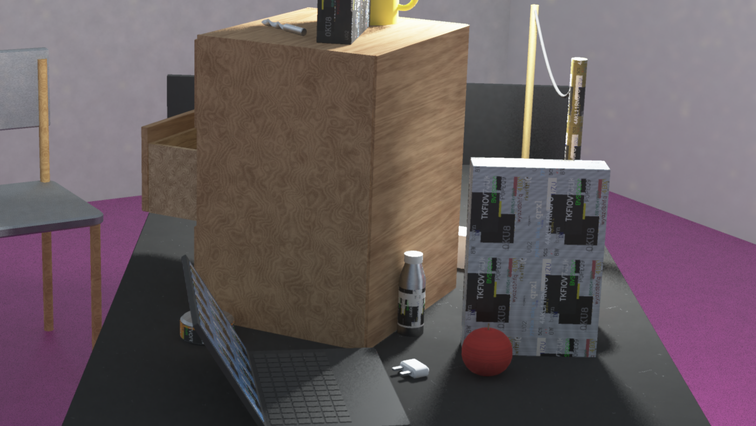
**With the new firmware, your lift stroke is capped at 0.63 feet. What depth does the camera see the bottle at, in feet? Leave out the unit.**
8

